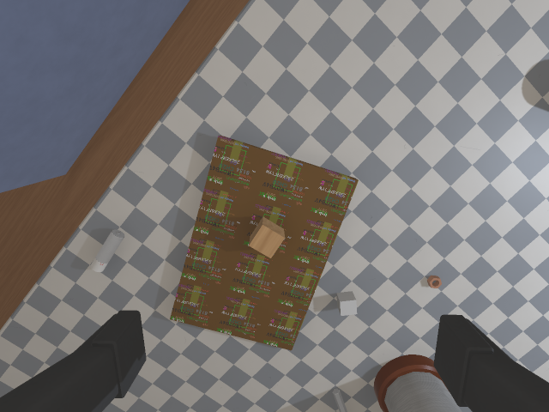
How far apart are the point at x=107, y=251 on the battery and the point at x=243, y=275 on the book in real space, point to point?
Approx. 14.7 cm
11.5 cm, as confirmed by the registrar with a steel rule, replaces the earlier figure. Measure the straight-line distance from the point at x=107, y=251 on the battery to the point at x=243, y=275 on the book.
11.5 cm
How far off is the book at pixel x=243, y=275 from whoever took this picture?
Approx. 27.4 cm
